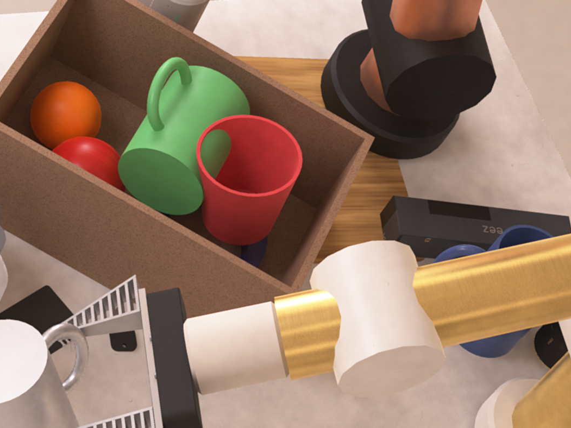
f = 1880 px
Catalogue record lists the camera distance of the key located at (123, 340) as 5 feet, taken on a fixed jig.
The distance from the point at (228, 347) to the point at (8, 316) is 1 foot.
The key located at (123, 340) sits 5 feet from the camera.
